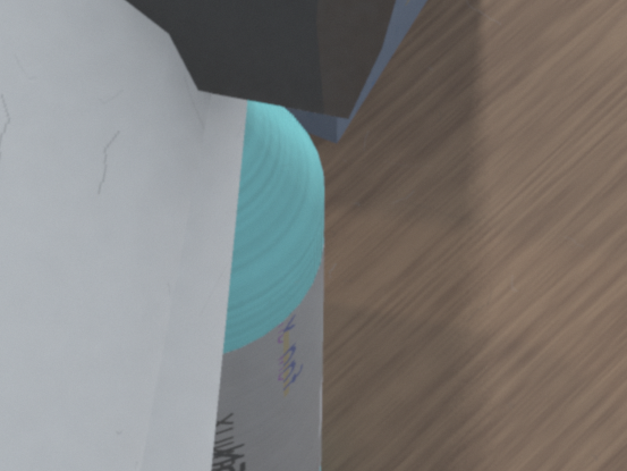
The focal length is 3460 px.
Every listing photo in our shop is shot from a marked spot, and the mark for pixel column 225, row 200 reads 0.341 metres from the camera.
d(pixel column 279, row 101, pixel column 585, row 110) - 0.359 metres
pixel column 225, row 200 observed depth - 0.341 metres
